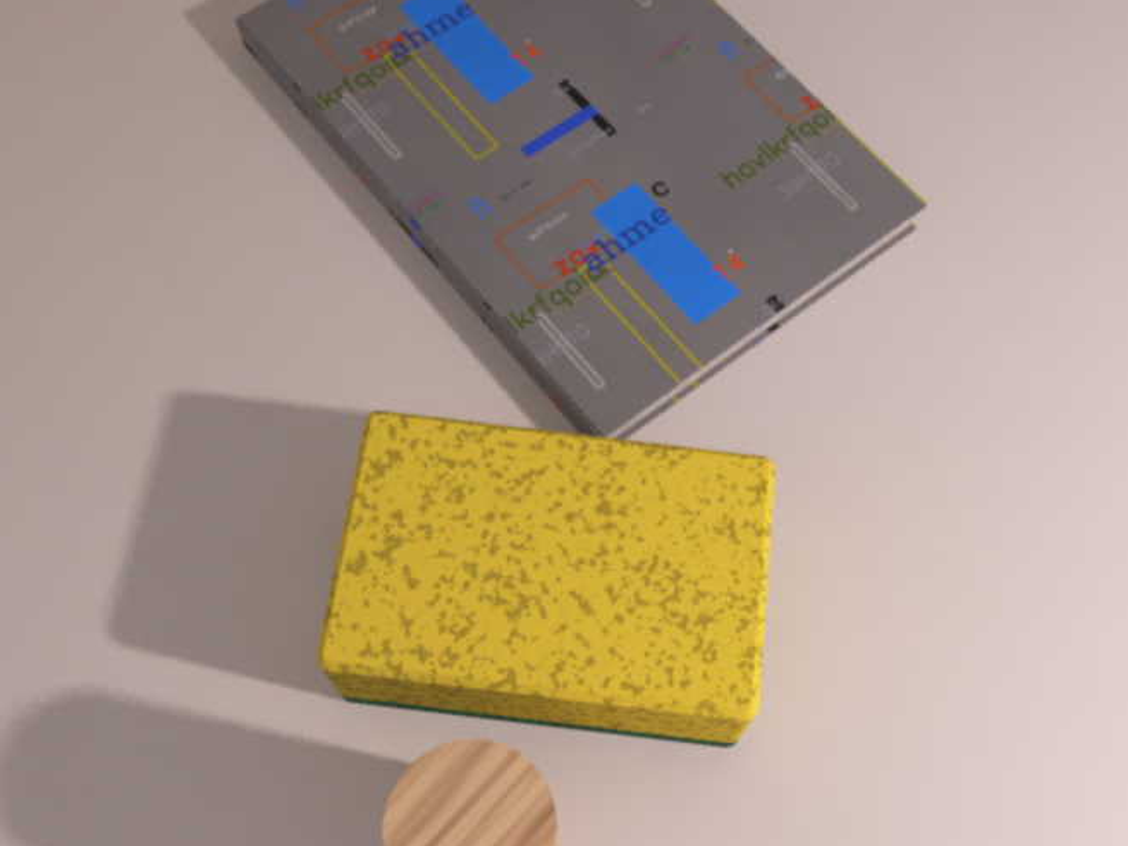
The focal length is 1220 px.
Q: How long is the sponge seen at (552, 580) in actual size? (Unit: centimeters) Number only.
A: 10.6
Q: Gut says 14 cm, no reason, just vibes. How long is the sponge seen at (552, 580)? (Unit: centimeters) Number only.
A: 10.6
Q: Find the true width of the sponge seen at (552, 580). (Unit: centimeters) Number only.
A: 7.5
